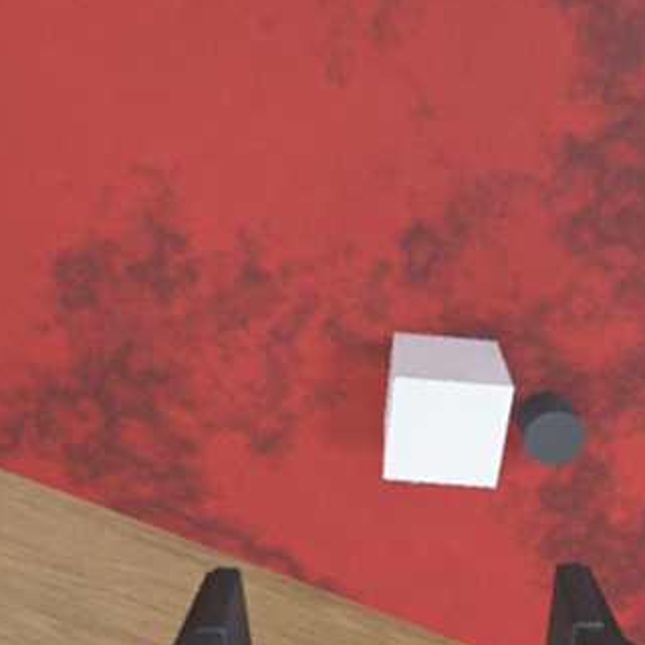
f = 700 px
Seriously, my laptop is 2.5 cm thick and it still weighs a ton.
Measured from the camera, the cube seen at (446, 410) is 30 cm away.
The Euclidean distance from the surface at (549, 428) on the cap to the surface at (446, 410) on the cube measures 7 cm.
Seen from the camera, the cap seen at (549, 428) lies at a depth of 34 cm.
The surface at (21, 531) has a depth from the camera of 126 cm.
